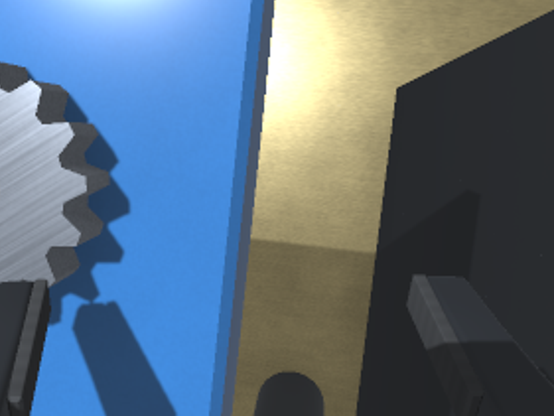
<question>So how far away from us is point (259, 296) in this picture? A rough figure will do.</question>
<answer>98 cm.</answer>
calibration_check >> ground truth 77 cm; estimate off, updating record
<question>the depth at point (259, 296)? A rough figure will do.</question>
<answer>You said it's 77 cm.</answer>
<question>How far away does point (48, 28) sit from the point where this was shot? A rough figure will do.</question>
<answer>The depth is 10 cm.</answer>
